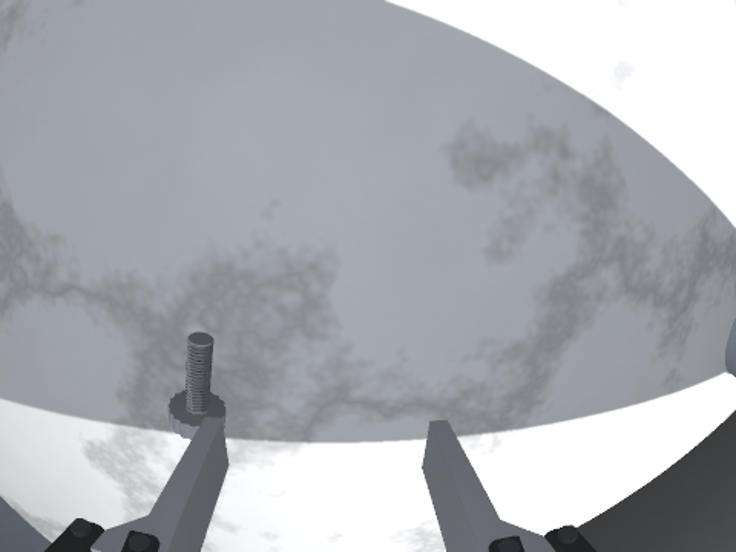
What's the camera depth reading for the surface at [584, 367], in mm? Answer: 196
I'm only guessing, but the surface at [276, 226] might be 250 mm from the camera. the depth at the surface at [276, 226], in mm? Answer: 156
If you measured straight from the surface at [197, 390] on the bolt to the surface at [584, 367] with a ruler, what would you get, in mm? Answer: 205
